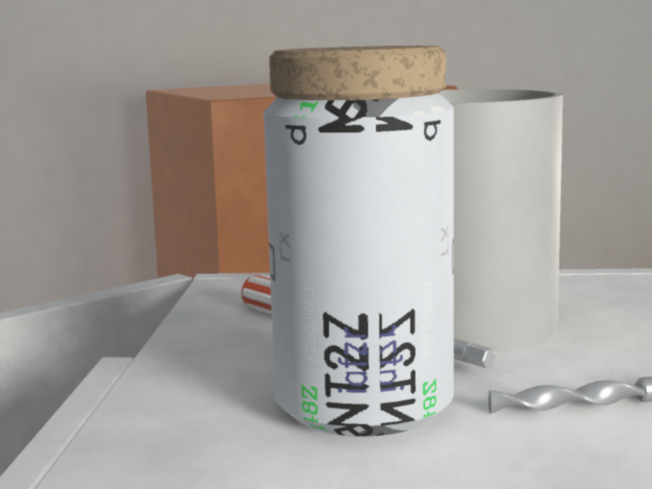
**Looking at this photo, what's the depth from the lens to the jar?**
31.1 cm.

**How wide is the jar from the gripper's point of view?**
6.1 cm.

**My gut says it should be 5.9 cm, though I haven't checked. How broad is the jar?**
6.1 cm.

